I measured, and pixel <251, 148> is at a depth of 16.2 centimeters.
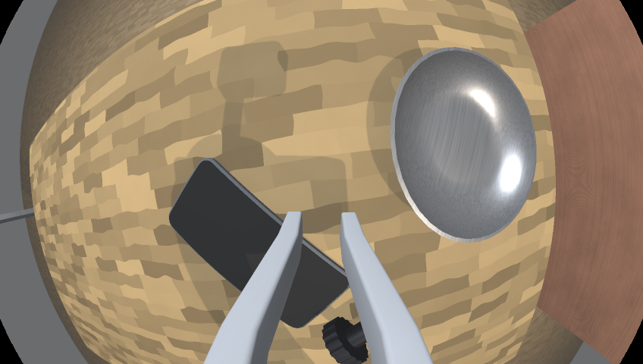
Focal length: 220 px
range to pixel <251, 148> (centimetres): 16.2
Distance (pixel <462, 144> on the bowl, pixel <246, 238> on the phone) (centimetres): 19.4
